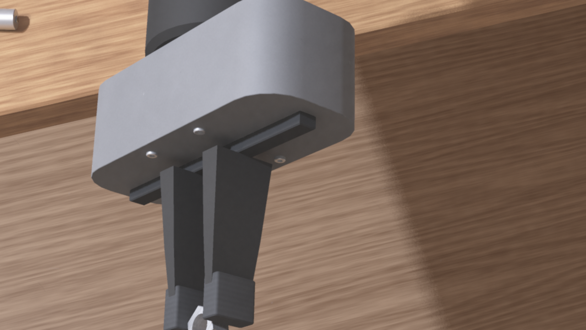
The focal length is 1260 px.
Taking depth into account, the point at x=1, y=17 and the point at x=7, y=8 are 0.8 cm apart.
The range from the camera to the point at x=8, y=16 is 85.4 cm.
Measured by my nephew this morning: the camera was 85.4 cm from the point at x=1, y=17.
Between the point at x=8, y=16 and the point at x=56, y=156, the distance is 97.6 cm.
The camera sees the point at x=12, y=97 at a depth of 83.8 cm.
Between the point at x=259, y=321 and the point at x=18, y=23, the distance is 88 cm.
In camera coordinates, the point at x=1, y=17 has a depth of 85.4 cm.
